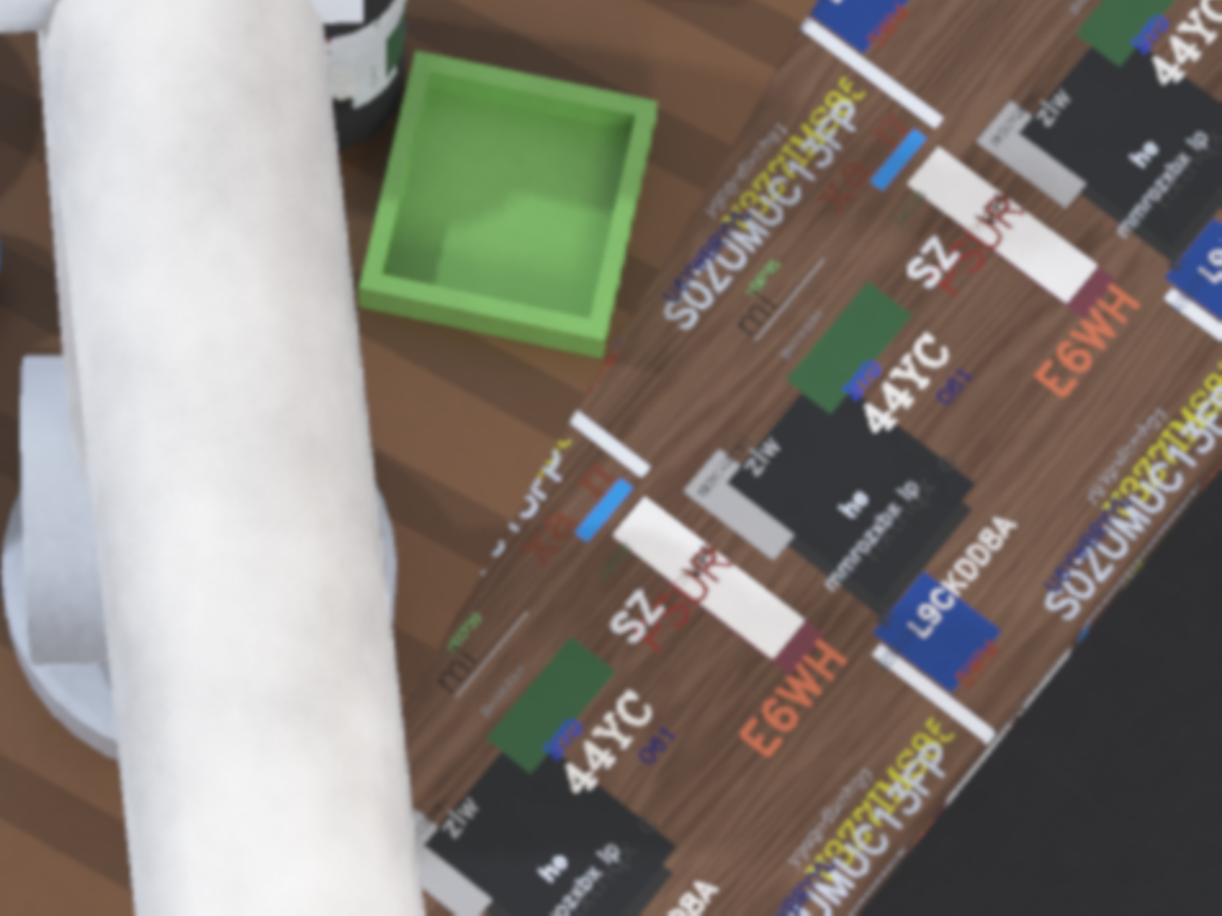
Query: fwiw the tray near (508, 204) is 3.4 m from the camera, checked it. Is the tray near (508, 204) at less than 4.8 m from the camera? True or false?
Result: True.
